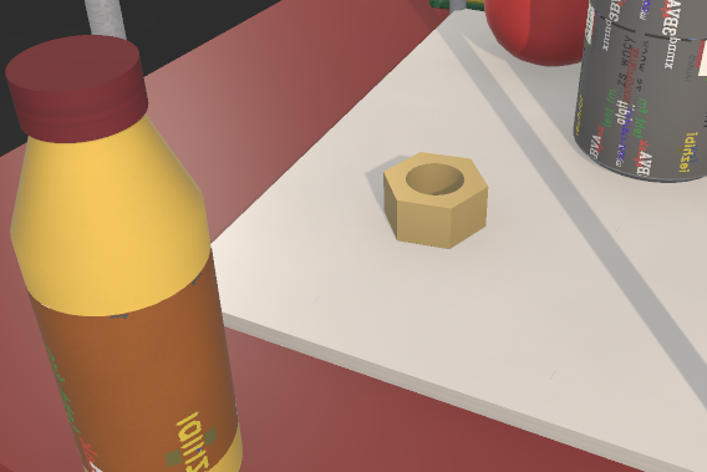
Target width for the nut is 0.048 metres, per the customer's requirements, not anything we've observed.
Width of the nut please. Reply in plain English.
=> The physical width of the nut comes out to 0.043 metres.
